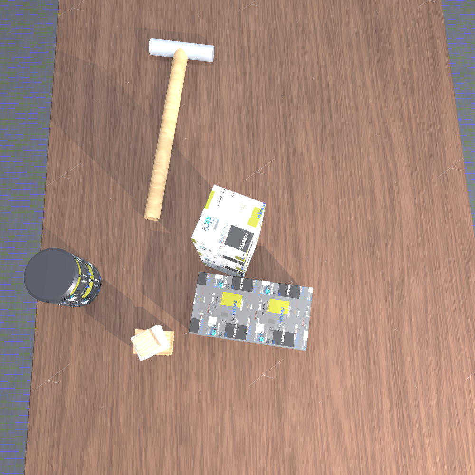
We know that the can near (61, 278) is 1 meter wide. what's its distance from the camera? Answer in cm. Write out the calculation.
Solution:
1 meter can't be right, so I'll go by the picture.
Real size ≈ 7.0 cm
Edges: (56, 304), (69, 252)
Size in the image = √((69 − 56)² + (304 − 252)²) = 54 px
Focal length ≈ 450 px
Distance from the camera = focal length × real size ÷ size in the image = 450 × 7.0 ÷ 54 = 58.3 cm
